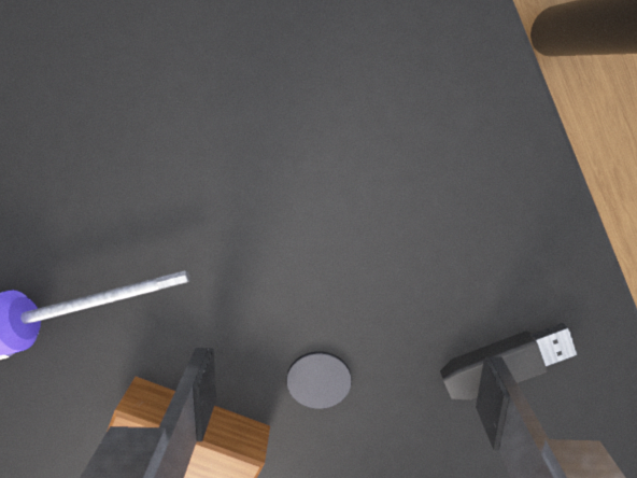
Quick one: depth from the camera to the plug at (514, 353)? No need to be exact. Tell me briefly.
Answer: It's 17 cm away.
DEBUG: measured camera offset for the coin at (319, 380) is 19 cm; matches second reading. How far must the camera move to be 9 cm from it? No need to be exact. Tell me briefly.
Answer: Going by the figure you gave, it's 10 cm.
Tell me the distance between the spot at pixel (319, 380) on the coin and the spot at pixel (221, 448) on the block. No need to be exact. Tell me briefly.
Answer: 4 cm
